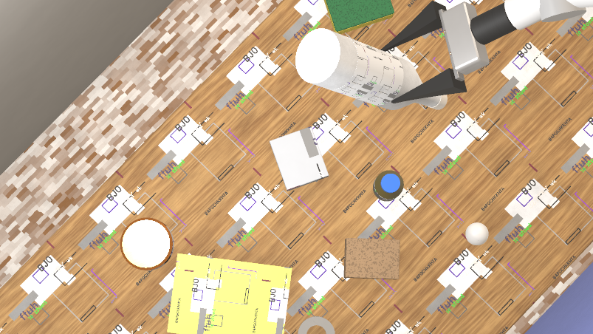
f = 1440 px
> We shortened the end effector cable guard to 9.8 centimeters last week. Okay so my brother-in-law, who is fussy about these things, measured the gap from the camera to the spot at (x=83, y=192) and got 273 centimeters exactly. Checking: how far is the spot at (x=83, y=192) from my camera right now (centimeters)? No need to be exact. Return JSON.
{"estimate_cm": 273}
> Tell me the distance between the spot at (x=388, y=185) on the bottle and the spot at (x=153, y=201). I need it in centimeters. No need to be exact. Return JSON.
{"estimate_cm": 35}
